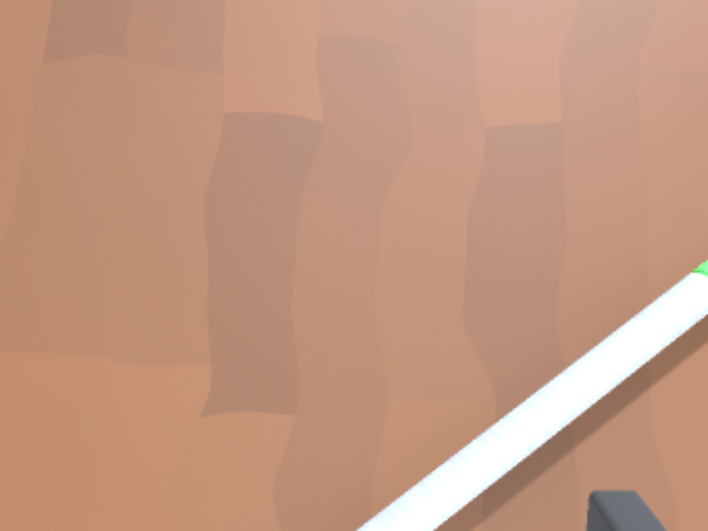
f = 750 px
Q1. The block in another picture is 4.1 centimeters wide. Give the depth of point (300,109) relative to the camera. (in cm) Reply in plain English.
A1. In camera coordinates, point (300,109) has a depth of 17.5 centimeters.

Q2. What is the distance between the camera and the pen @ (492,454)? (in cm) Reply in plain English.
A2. The pen @ (492,454) has a depth from the camera of 14.9 centimeters.

